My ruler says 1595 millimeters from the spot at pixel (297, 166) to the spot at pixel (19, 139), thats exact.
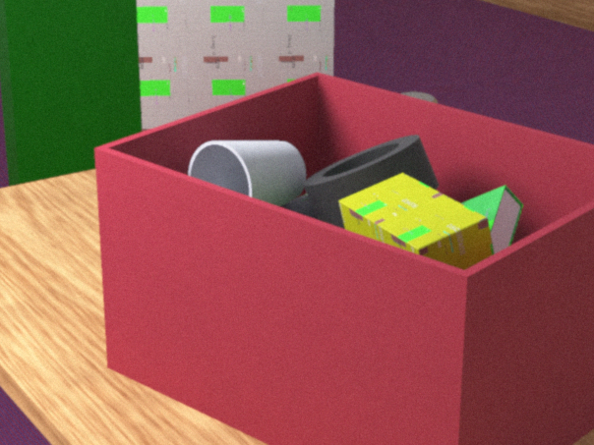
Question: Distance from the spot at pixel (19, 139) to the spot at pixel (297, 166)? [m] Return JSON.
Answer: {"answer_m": 1.595}

